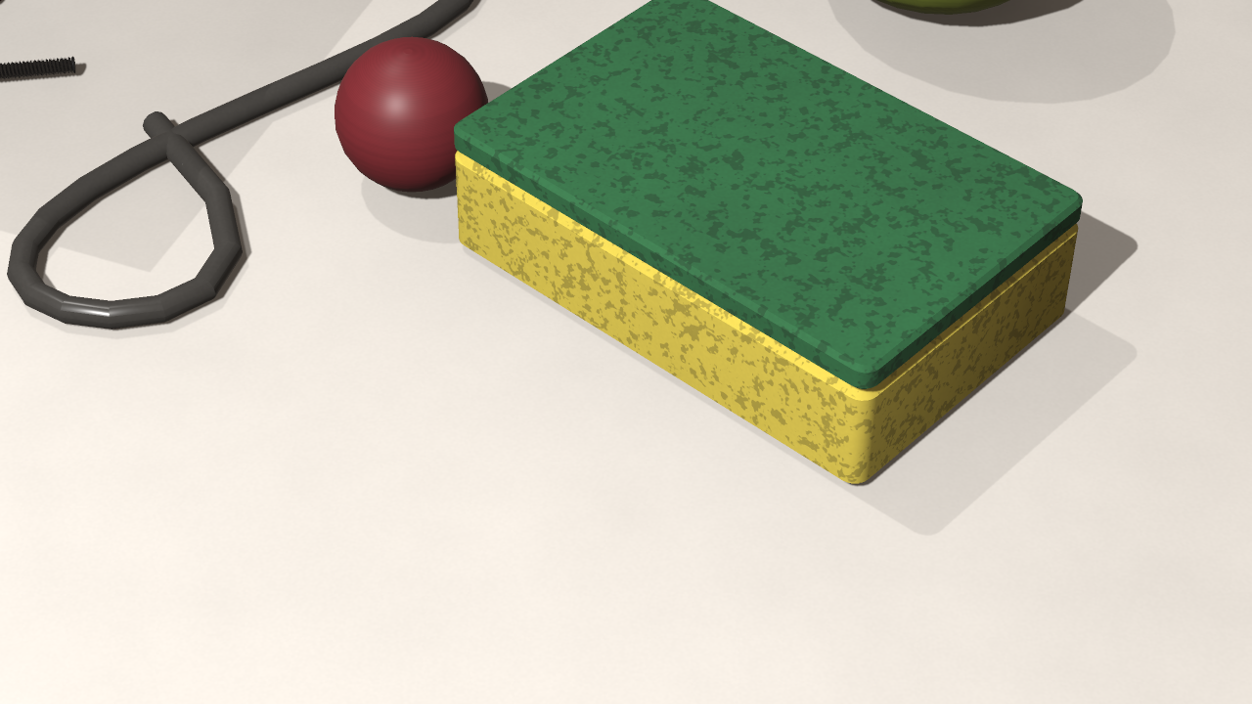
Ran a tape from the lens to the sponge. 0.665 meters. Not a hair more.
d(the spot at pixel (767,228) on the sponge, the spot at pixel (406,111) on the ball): 0.115 meters
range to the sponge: 0.665 meters
